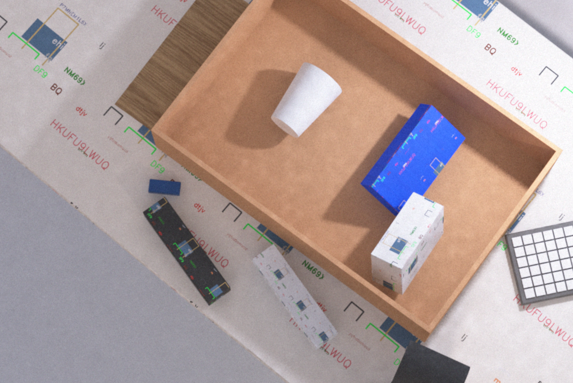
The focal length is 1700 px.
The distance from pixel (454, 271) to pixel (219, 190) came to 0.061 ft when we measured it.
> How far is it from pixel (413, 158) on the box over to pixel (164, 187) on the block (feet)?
1.5 ft
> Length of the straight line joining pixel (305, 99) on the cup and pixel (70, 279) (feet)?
3.8 ft
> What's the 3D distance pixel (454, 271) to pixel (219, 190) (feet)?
Roughly 1.5 ft. The 0.061 ft figure must have the wrong number or unit.
